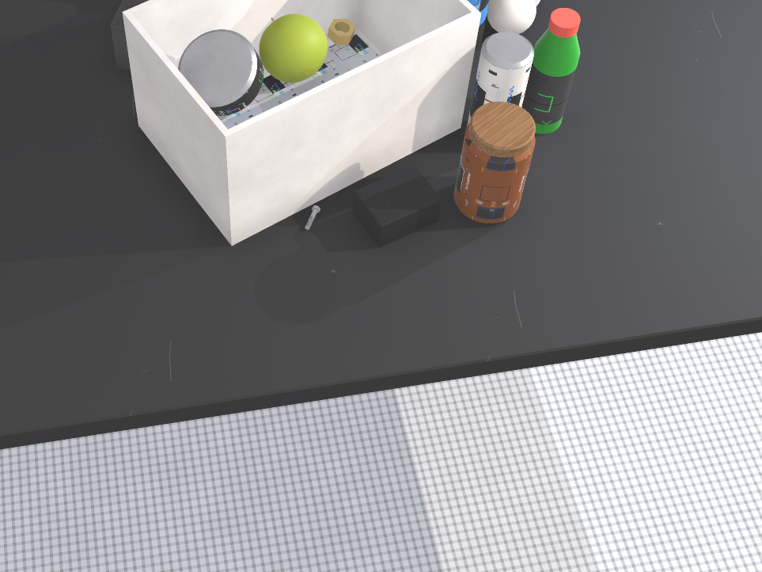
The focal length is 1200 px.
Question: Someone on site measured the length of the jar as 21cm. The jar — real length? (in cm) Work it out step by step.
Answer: True span ≈ 21.0 cm (as stated)
Answer: 21.0 cm
